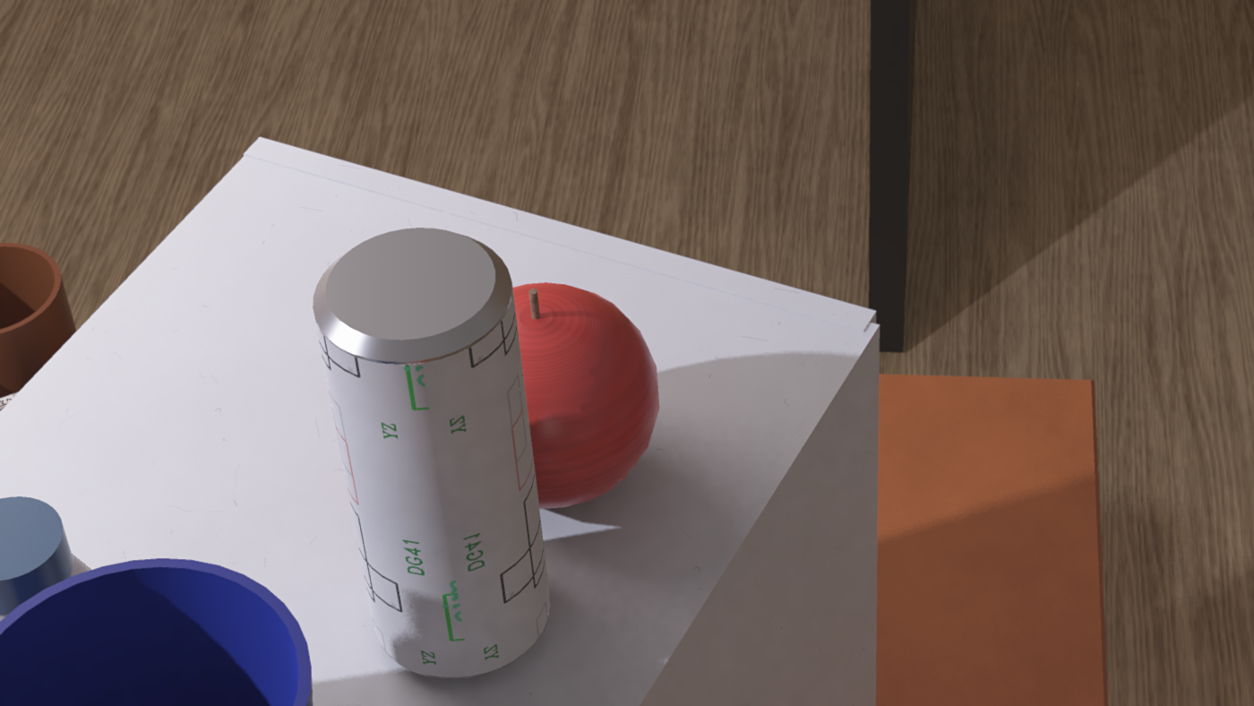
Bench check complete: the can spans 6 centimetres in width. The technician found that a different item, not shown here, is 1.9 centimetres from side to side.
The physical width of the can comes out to 6 centimetres.
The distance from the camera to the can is 78 centimetres.
